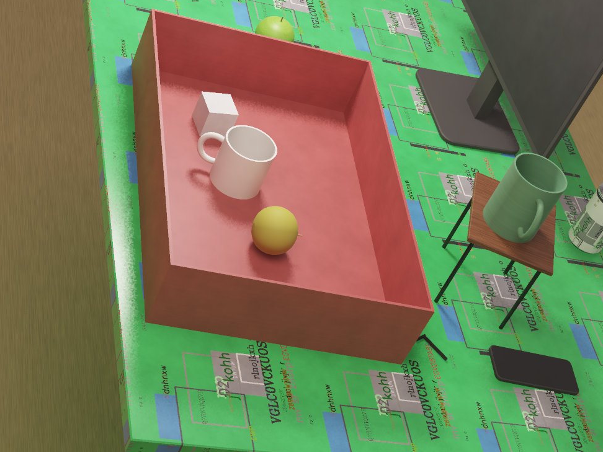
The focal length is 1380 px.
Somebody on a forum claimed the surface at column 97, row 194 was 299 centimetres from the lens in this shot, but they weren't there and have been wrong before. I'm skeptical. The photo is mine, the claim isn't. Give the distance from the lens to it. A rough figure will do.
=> 318 centimetres
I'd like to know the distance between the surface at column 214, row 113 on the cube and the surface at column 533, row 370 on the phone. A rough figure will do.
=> 66 centimetres
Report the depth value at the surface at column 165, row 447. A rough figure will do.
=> 181 centimetres
